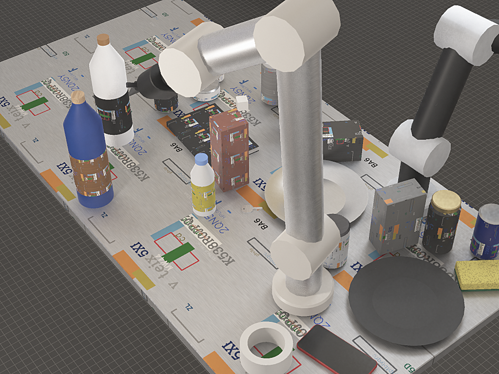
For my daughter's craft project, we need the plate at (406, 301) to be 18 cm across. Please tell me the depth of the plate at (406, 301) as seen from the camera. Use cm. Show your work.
Physical size: about 24.7 cm
Opposite edges: (349, 289), (464, 312)
Apparent size = sqrt((464 - 349)^2 + (312 - 289)^2) = 117 px
Focal length: about 840 px
Depth = focal length * physical size / apparent size = 840 * 24.7 / 117 = 177.3 cm
